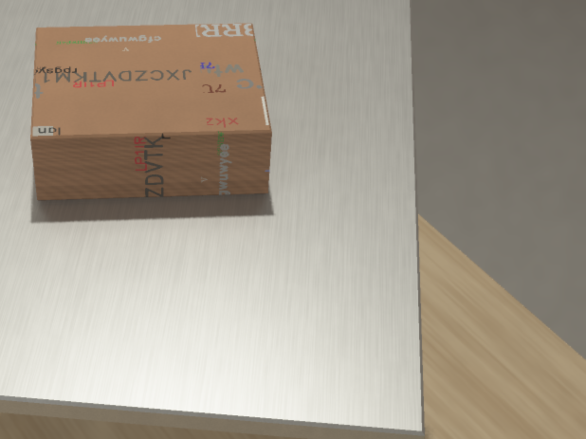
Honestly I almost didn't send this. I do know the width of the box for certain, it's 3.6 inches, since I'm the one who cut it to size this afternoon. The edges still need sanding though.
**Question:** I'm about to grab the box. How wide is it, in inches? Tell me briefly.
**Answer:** 3.6 inches wide.

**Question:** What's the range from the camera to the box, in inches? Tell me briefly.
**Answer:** 18.4 inches from the camera.

